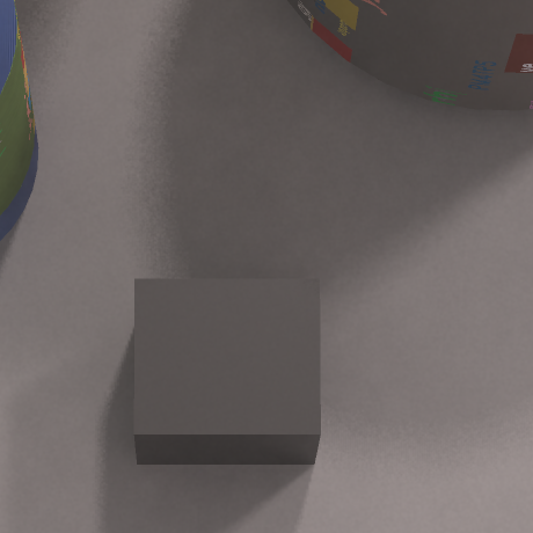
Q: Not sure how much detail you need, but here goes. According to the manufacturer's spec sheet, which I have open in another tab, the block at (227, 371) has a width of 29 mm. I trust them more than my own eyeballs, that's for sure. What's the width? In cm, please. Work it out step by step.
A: Actual span ≈ 2.9 cm, as given
There's nothing to calculate: the width is 2.9 cm.
